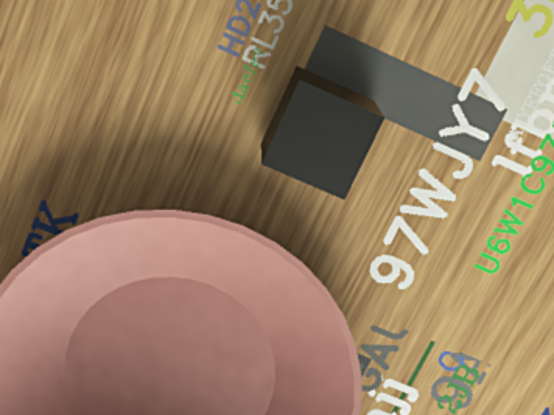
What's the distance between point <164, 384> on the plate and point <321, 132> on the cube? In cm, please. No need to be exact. Around 13 centimeters
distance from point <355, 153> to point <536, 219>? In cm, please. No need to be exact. Around 9 centimeters
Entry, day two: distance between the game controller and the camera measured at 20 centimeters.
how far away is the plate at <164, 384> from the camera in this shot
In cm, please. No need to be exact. Around 38 centimeters
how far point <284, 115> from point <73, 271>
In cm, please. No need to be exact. Around 11 centimeters
